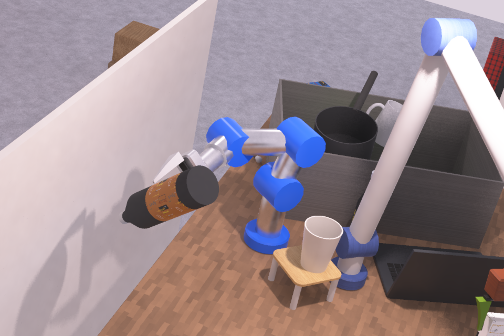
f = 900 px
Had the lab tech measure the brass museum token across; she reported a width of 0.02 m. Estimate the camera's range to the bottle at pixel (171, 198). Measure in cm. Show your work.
Real size ≈ 8.7 cm
Edge pixels: (160, 181), (175, 217)
Apparent size = √((175 − 160)² + (217 − 181)²) = 39 px
Distance = focal length × real size / apparent size = 900 × 8.7 / 39 = 200.8 cm
